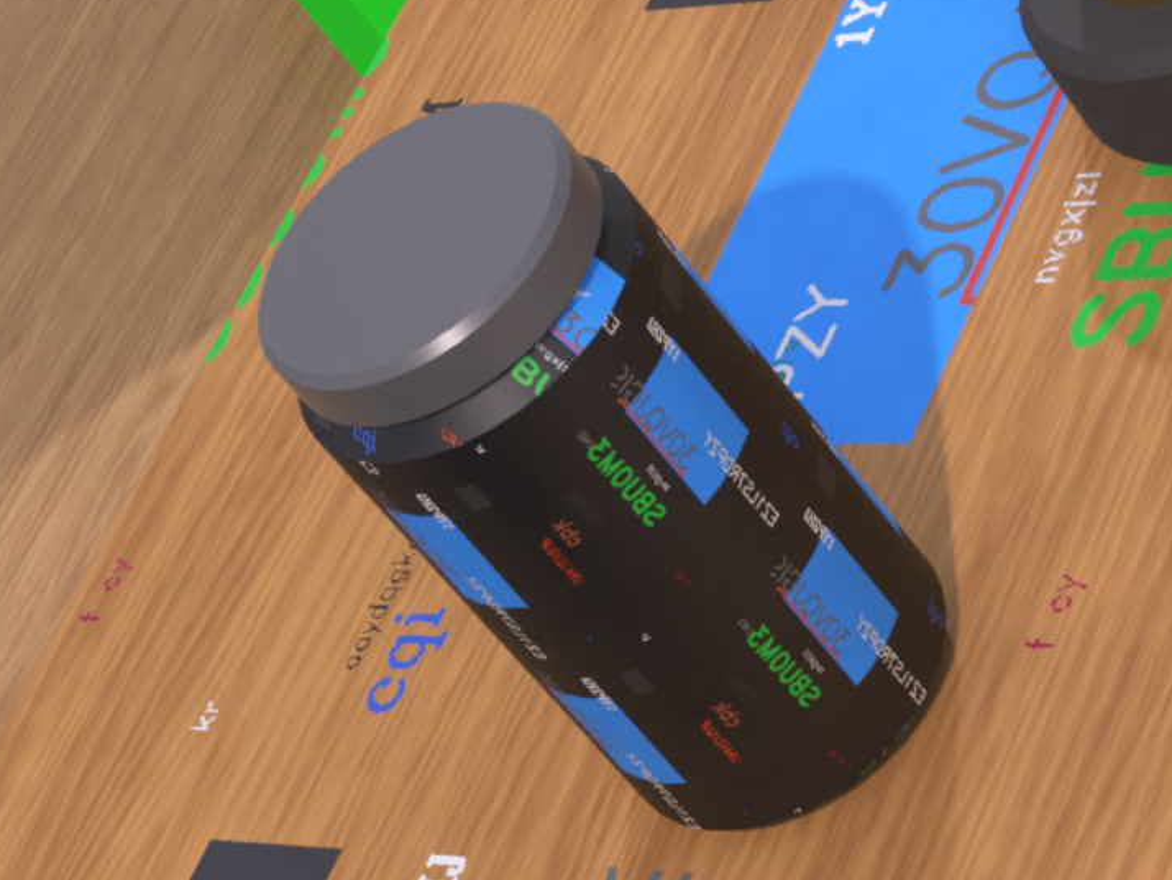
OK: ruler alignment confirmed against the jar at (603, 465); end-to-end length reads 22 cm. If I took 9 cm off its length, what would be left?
13 cm
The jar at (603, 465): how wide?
approx. 10.3 cm
